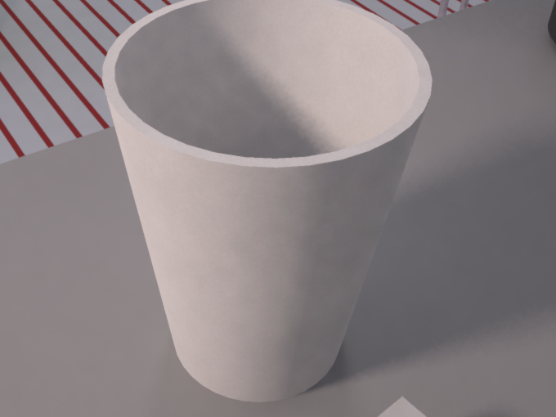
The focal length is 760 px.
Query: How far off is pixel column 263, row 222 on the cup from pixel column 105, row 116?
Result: approx 1393 millimeters
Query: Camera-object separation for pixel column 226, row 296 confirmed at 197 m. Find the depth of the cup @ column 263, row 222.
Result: 173 millimeters.
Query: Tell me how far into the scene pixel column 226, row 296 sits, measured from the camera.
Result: Roughly 197 millimeters. The 197 m figure must have the wrong number or unit.
